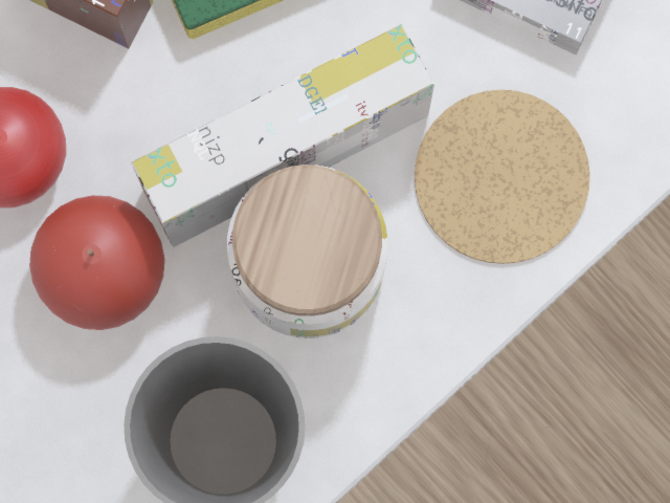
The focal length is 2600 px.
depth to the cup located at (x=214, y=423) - 1.4 m
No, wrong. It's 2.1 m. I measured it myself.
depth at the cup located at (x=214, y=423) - 2.1 m
